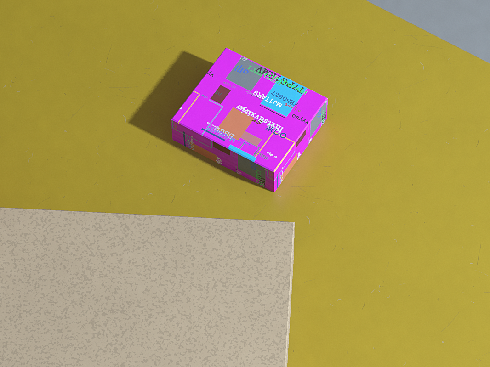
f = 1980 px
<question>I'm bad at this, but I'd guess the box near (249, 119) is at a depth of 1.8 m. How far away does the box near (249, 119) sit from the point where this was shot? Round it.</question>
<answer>~1.4 m</answer>
